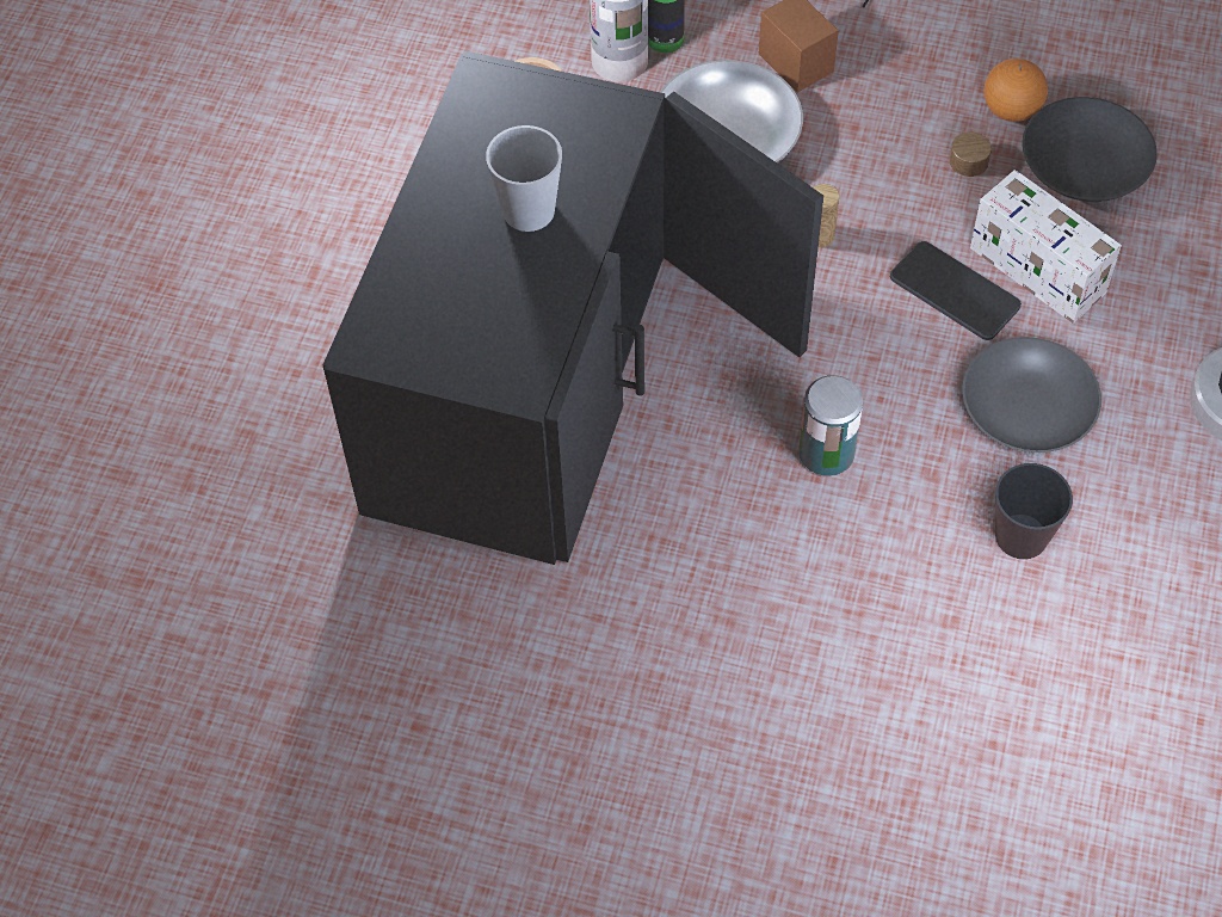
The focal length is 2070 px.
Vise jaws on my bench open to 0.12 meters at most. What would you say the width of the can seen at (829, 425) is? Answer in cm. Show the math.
Distance from the camera ≈ 235.2 cm
Endpoints: (802, 422), (858, 429)
Size in the image = √((858 - 802)² + (429 - 422)²) = 56 px
Real size = distance from the camera × size in the image / focal length = 235.2 × 56 / 2070 = 6.4 cm
